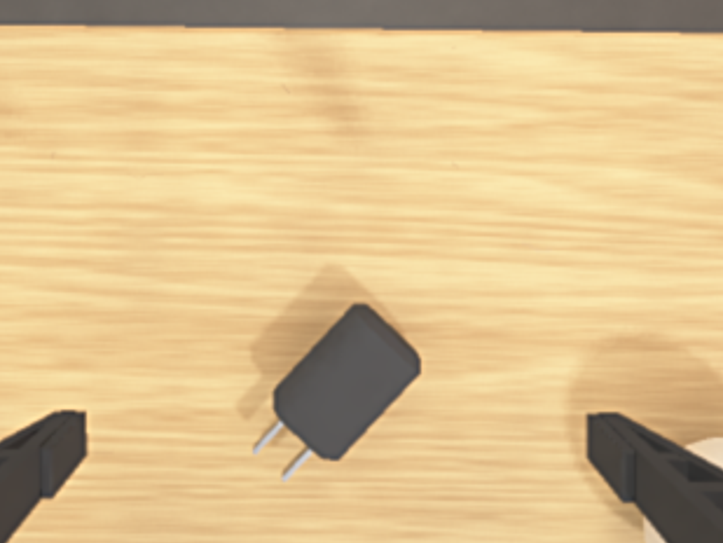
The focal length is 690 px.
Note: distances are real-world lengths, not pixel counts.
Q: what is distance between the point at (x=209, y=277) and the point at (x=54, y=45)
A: 94 mm
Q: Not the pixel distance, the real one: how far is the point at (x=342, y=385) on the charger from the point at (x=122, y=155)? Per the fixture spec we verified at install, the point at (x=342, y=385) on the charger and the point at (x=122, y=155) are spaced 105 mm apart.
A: 105 mm
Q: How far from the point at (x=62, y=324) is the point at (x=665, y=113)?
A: 217 mm
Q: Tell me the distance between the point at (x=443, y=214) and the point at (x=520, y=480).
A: 94 mm
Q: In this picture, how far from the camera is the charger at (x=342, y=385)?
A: 219 mm
